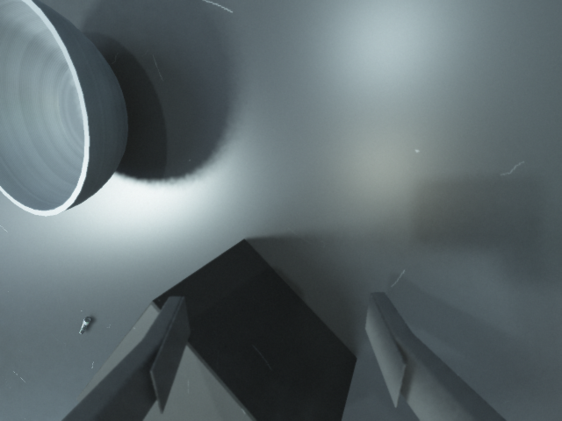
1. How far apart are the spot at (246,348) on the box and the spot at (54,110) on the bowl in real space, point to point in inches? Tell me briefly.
8.1 inches
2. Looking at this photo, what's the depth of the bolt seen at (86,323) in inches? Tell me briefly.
It's 10.4 inches away.
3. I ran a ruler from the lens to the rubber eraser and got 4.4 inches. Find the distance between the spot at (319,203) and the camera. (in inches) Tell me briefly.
Roughly 6 inches from the viewpoint.
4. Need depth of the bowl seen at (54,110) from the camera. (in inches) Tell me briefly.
I'd estimate 8.1 inches.
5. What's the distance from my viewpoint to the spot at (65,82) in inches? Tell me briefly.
It's about 7.8 inches away.
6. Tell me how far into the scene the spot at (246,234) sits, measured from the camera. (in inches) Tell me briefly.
Approximately 6.9 inches.
